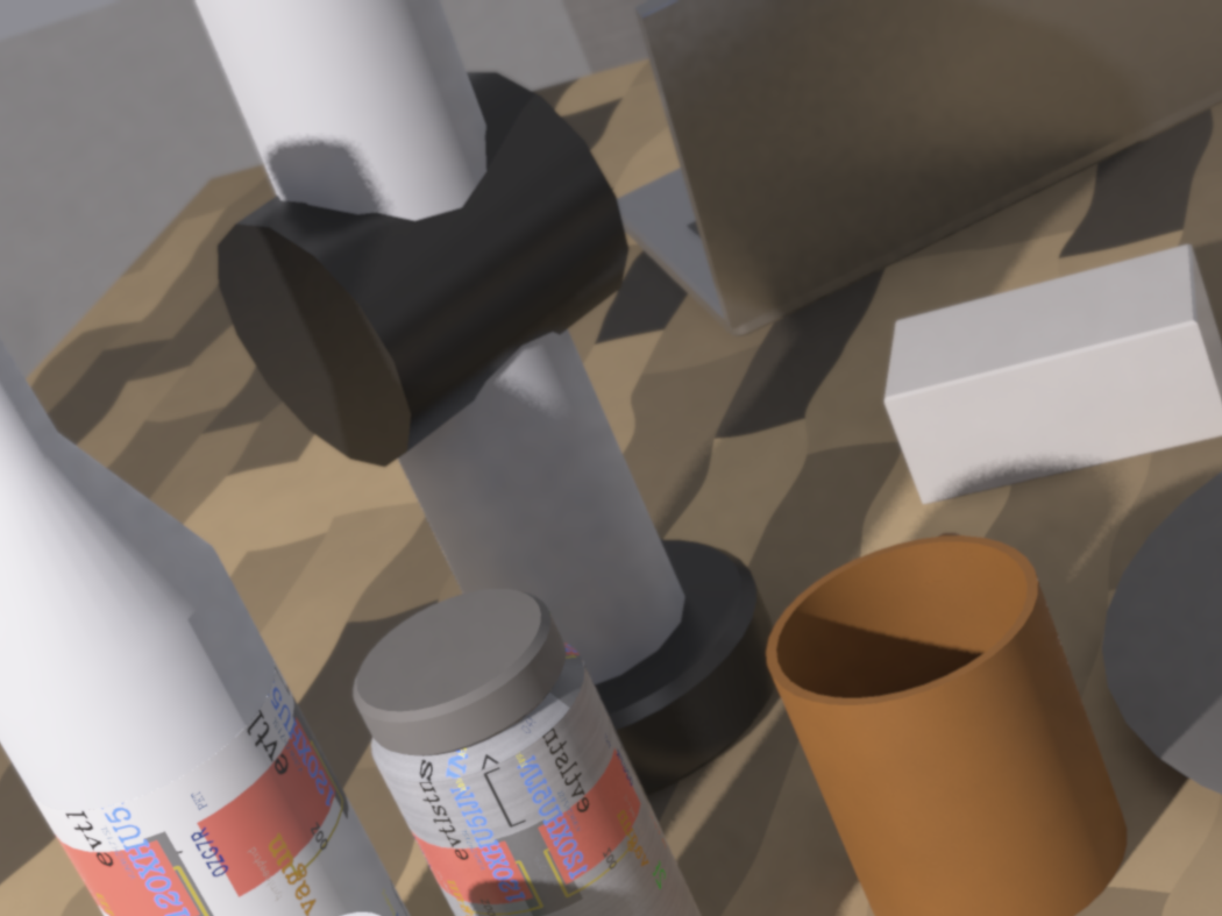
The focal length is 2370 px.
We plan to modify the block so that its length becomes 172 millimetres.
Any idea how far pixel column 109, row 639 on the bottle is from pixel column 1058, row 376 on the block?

Close to 394 millimetres.

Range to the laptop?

I'd estimate 1020 millimetres.

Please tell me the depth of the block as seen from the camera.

About 846 millimetres from the camera.

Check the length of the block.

Estimated 118 millimetres.

